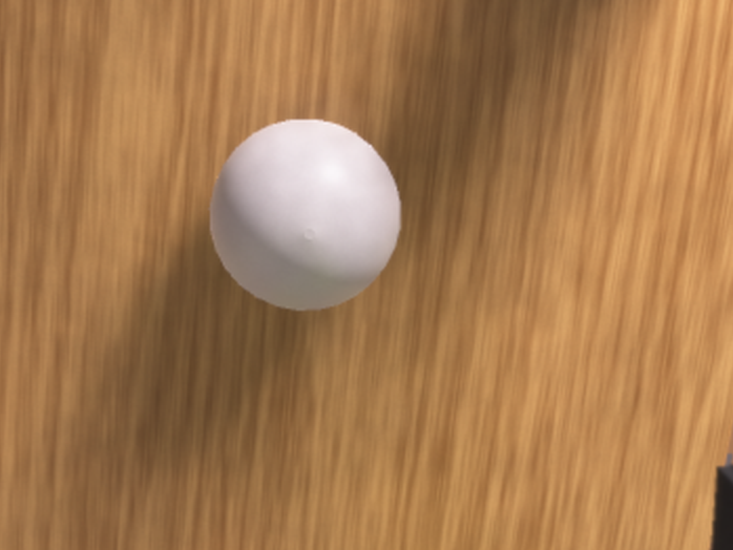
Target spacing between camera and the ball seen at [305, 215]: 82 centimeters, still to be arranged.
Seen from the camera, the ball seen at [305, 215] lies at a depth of 35 centimeters.
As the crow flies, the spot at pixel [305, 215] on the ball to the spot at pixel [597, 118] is 13.4 centimeters.
